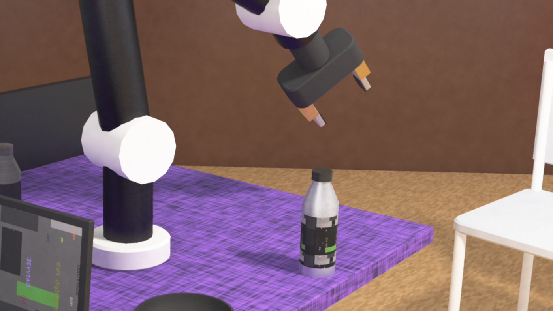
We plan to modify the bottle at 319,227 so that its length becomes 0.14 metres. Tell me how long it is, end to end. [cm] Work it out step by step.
Depth ≈ 142.5 cm
Edge pixels: (316, 277), (322, 168)
Span in pixels = √((322 - 316)² + (277 - 168)²) = 109 px
Focal length ≈ 980 px
Physical span = depth × span in pixels / focal length = 142.5 × 109 / 980 = 15.8 cm
